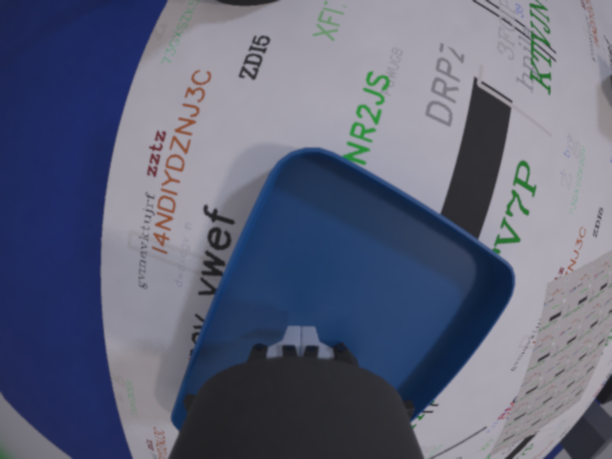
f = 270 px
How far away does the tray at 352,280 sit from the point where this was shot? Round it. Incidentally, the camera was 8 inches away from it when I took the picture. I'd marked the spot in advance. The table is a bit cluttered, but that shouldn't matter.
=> 8 inches
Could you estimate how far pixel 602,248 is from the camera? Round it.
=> 8 inches
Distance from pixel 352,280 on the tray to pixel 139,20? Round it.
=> 73 inches
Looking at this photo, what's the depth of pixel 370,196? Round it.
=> 7 inches
